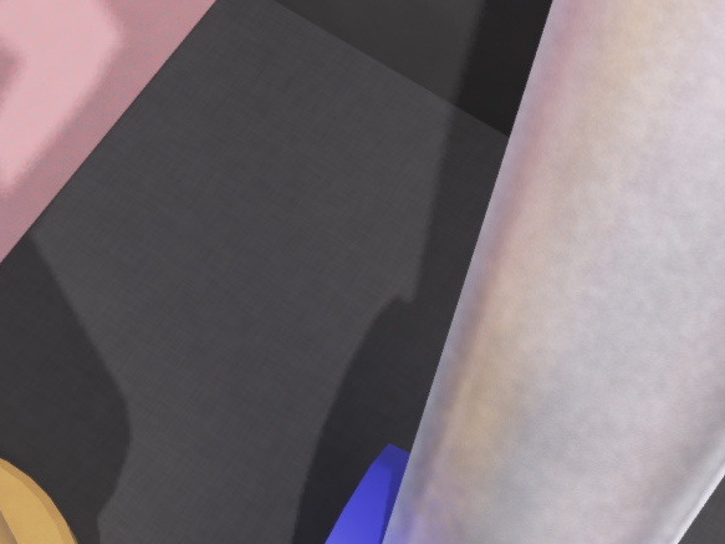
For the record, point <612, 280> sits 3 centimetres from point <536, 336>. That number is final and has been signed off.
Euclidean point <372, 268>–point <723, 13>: 42 centimetres
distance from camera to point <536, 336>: 30 centimetres
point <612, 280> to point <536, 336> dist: 3 centimetres
